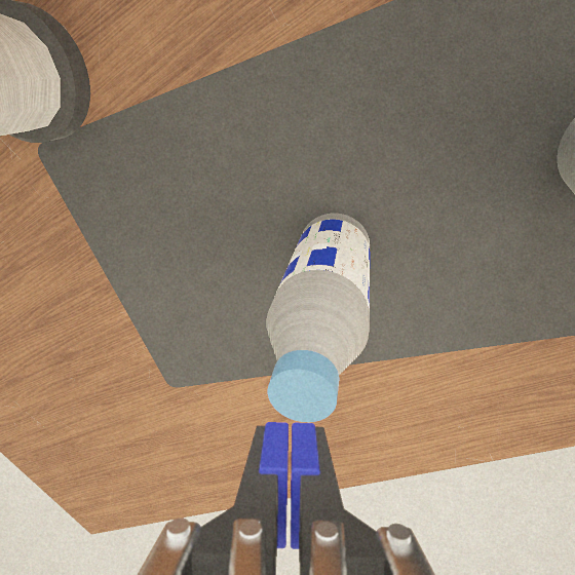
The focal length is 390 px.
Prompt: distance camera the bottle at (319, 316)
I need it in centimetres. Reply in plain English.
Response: It's about 18.7 cm away.

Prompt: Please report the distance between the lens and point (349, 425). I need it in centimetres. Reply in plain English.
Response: Looks like 40.2 cm.

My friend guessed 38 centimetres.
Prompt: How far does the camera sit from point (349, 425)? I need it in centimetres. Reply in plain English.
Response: Approximately 40.2 cm.

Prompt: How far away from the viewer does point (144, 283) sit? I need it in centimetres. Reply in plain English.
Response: I'd say 36.5 cm.

